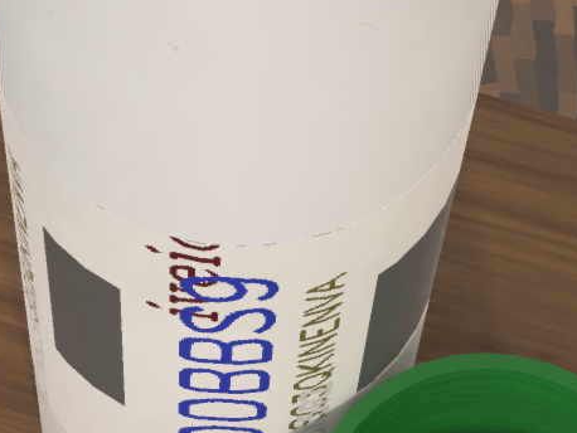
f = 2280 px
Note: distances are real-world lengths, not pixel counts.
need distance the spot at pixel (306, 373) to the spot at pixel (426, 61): 3.5 in.
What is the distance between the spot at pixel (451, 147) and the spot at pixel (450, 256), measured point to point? 6.3 in.
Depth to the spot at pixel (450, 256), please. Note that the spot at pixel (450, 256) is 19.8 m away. Roughly 19.8 in. The 19.8 m figure must have the wrong number or unit.
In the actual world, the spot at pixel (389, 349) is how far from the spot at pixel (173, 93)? 4.3 in.
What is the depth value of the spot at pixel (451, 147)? 13.5 in.
